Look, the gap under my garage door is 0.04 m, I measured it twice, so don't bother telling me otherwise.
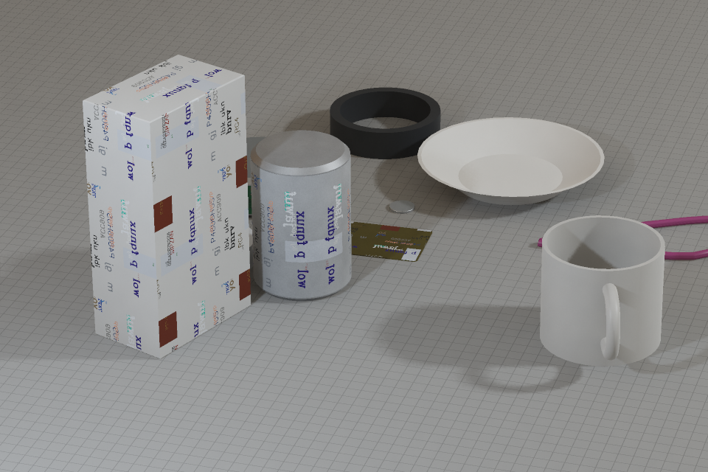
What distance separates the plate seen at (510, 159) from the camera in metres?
2.32
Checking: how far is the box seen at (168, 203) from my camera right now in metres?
1.99
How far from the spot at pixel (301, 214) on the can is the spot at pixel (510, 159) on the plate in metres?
0.3
